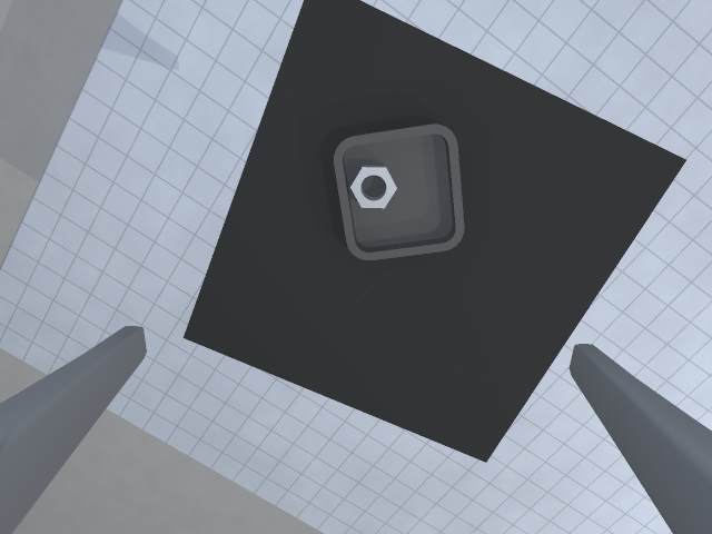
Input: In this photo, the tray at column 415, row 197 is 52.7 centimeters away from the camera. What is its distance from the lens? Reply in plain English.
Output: Seen from the camera, the tray at column 415, row 197 lies at a depth of 52.7 centimeters.
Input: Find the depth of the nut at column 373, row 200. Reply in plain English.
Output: The camera is separated from the nut at column 373, row 200 by 50.7 centimeters.
